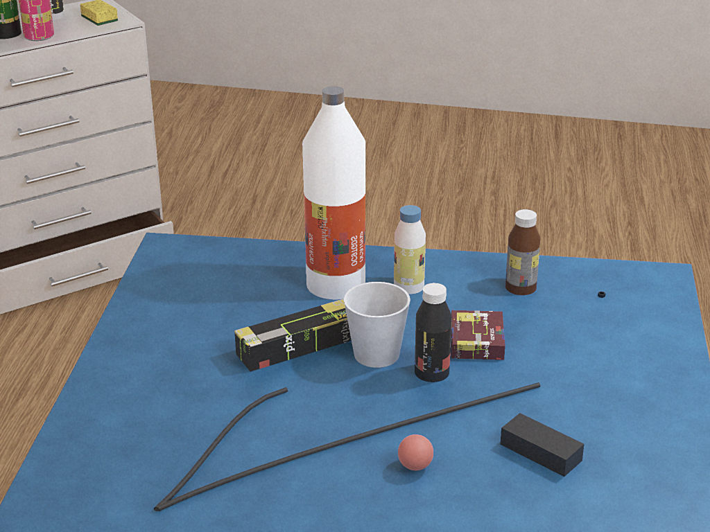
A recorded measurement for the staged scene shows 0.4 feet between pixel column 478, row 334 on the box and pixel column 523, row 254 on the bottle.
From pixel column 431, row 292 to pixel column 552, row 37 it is 6.7 feet.
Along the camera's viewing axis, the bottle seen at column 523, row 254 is 4.5 feet out.
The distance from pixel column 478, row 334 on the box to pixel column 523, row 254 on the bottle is 0.4 feet.
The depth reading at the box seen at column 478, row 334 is 4.3 feet.
